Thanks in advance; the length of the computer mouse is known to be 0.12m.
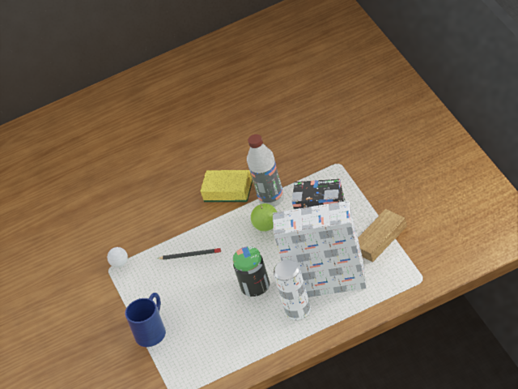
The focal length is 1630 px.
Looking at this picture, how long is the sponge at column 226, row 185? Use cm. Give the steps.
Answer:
Distance from the camera ≈ 359.8 cm
Endpoints: (201, 186), (251, 186)
Apparent size = 251 - 201 = 50 px
Real size = distance from the camera × apparent size / focal length = 359.8 × 50 / 1630 = 11.0 cm
